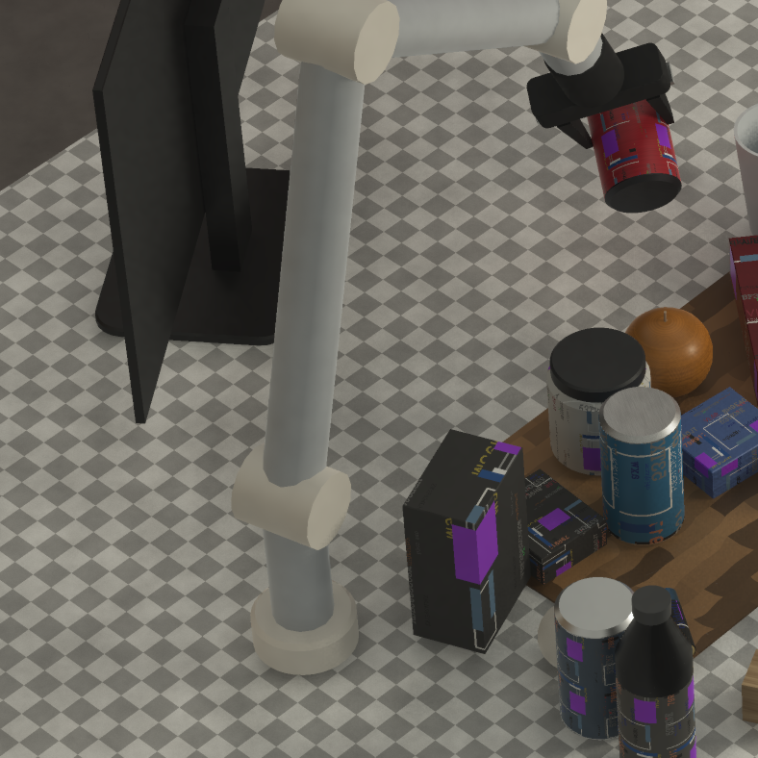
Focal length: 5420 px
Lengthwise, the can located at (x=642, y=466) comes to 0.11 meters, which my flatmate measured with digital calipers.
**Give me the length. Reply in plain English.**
The overall length of the can located at (x=642, y=466) works out to 0.11 meters.

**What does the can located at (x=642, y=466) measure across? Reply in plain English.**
The span of the can located at (x=642, y=466) from edge to edge is 0.05 meters.

